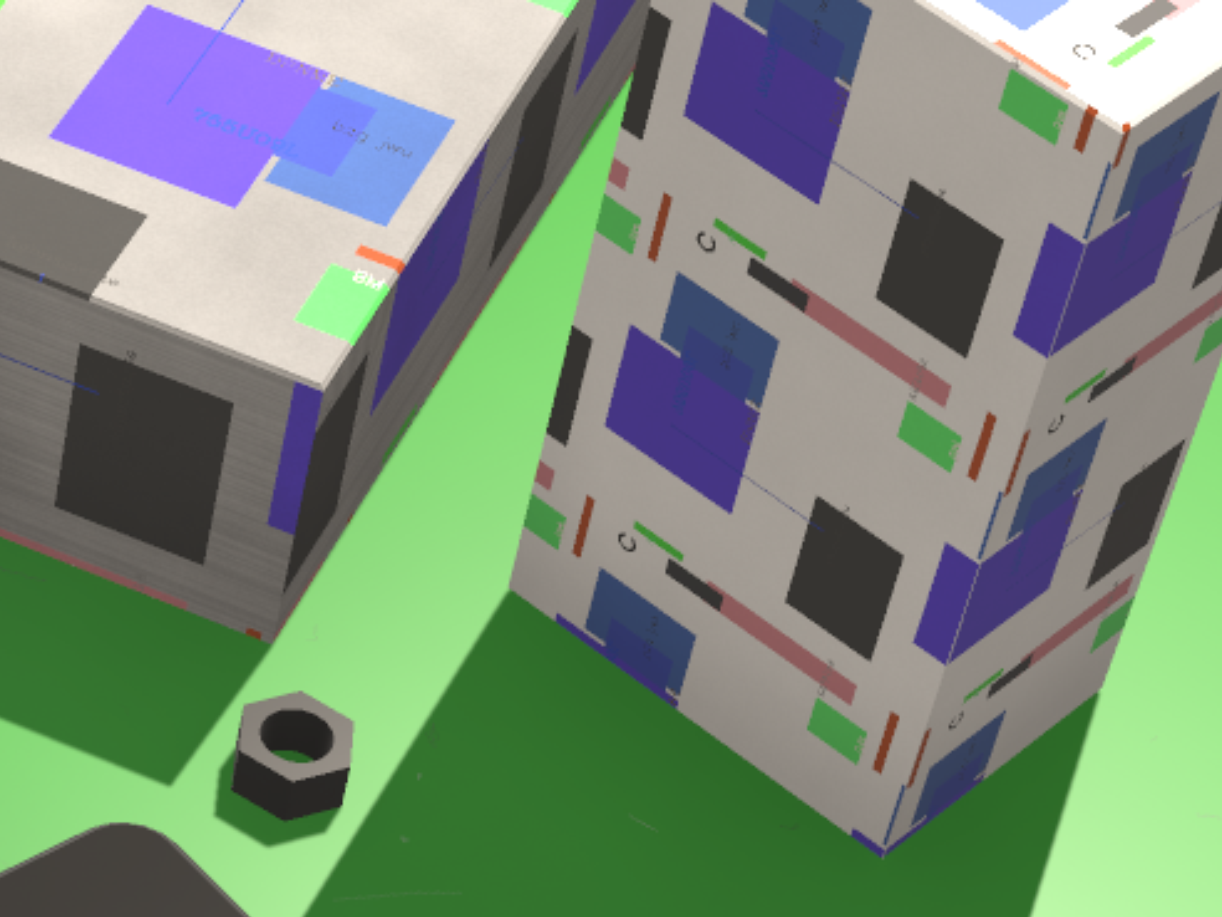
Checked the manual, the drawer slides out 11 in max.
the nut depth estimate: 37 in.
